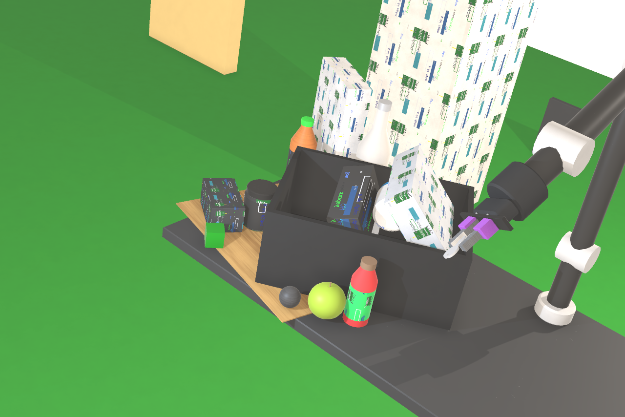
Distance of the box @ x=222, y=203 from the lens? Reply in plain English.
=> Along the camera's viewing axis, the box @ x=222, y=203 is 174cm out.
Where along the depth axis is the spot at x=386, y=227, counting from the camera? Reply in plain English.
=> Seen from the camera, the spot at x=386, y=227 lies at a depth of 167cm.
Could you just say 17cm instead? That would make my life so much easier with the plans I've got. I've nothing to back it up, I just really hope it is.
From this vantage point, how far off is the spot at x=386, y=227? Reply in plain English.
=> Relative to the camera, the spot at x=386, y=227 sits at a depth of 167cm.
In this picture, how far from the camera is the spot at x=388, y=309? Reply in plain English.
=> The camera is separated from the spot at x=388, y=309 by 160cm.
